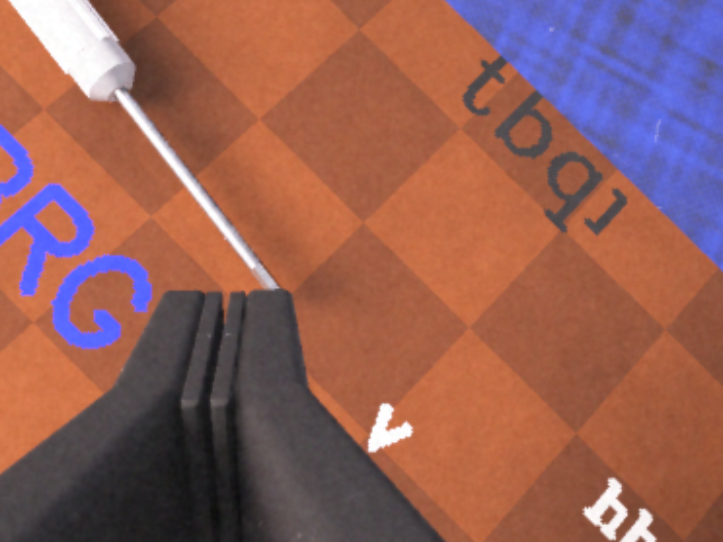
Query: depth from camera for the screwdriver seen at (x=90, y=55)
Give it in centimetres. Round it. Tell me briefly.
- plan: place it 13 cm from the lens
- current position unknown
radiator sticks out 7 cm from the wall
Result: The screwdriver seen at (x=90, y=55) sits about 18 cm away.
